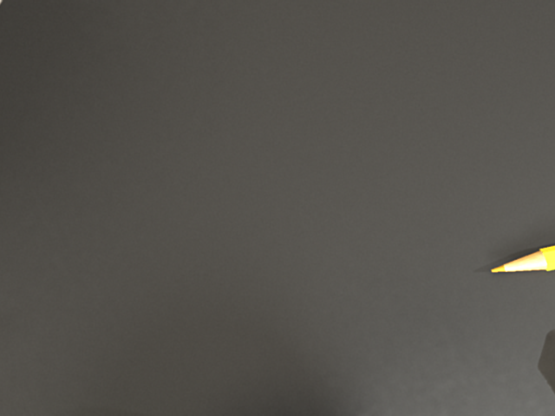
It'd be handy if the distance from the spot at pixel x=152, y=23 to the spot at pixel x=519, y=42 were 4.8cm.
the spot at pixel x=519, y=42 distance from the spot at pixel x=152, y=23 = 25.3cm
